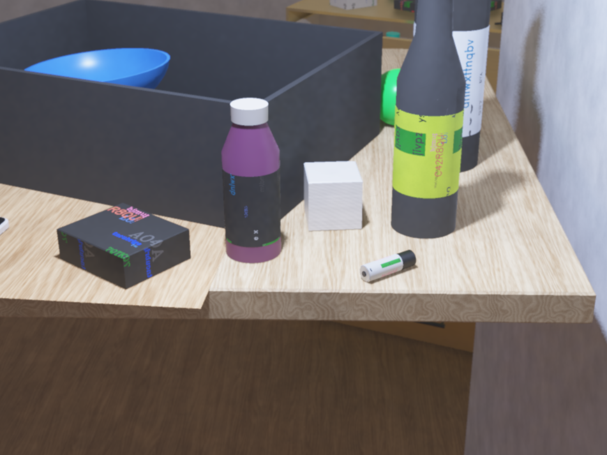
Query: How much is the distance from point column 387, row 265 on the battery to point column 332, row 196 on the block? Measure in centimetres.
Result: About 10.2 cm
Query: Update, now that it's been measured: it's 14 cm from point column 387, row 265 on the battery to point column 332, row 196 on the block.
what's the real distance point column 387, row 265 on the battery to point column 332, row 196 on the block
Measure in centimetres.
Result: 14 cm
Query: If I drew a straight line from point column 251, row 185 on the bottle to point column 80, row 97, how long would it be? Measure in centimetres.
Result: About 28.5 cm
